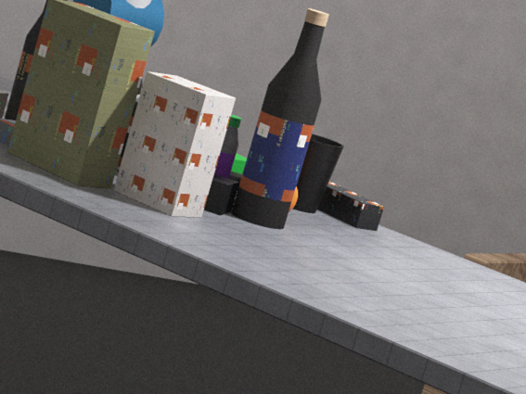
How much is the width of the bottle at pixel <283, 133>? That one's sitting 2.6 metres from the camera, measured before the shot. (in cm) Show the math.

Distance from the camera ≈ 260.0 cm (from the question)
Opposite edges: (260, 110), (314, 125)
Apparent span = √((314 - 260)² + (125 - 110)²) = 56 px
Focal length ≈ 2030 px
Actual span = distance from the camera · apparent span / focal length = 260.0 · 56 / 2030 = 7.2 cm
